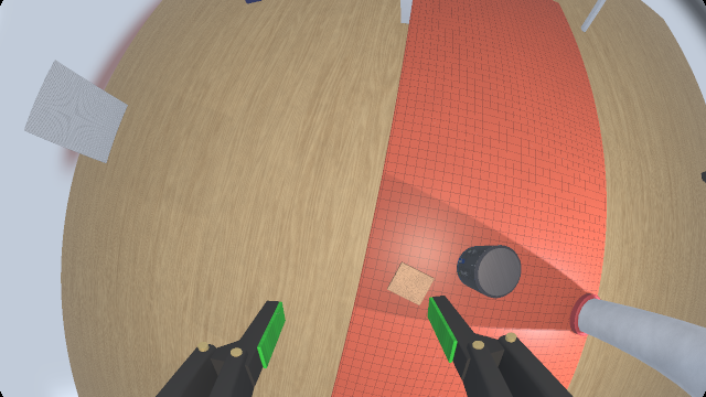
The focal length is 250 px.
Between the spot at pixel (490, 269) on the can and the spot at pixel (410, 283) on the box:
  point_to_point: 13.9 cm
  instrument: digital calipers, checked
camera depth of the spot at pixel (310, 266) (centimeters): 118.9
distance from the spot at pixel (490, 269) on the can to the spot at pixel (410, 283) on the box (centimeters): 13.9
